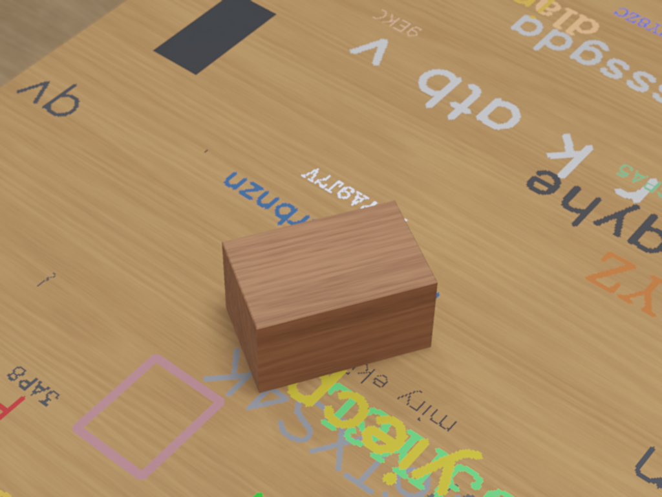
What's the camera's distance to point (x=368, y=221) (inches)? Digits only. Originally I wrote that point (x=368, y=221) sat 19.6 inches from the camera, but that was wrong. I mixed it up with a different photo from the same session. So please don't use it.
15.8
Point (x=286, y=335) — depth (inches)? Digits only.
15
